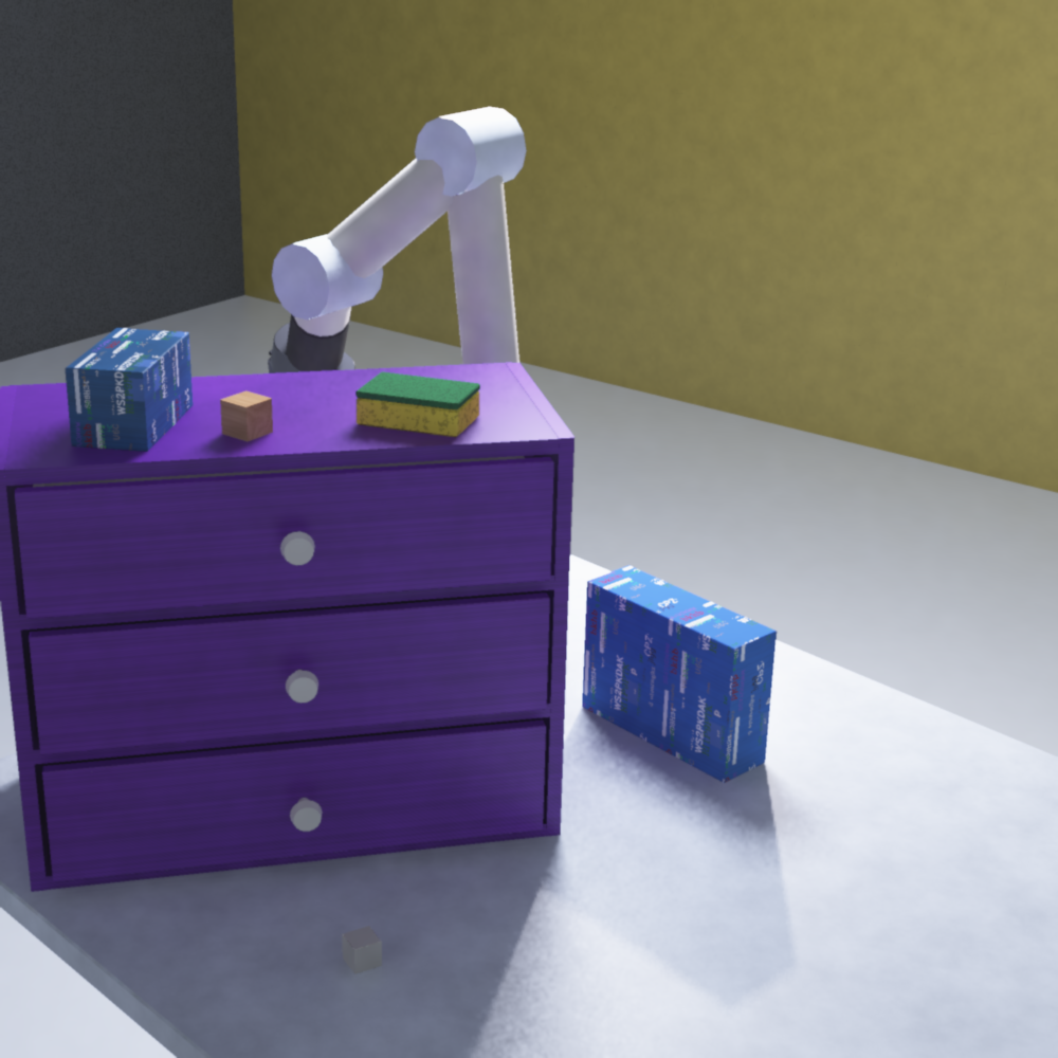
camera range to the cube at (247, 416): 4.7 ft
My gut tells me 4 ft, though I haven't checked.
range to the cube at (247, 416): 4.7 ft
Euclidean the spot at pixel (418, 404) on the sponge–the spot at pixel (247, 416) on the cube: 0.5 ft
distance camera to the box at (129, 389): 4.5 ft
